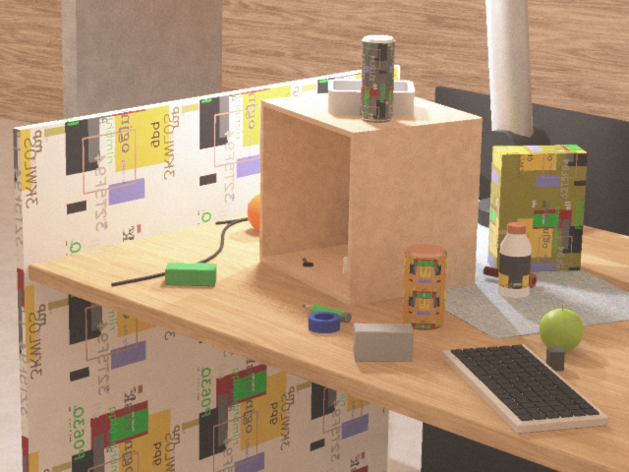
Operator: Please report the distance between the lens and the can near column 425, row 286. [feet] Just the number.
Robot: 8.8
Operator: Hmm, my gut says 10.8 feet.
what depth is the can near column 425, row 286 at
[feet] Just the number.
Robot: 8.8
